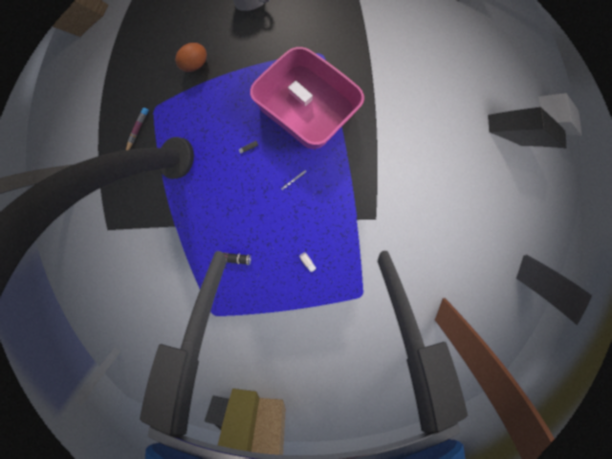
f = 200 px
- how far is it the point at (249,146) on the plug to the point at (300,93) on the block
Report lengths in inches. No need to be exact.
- 5 inches
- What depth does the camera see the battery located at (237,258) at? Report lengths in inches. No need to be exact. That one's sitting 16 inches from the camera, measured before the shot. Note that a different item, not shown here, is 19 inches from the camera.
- 16 inches
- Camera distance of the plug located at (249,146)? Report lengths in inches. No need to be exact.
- 14 inches
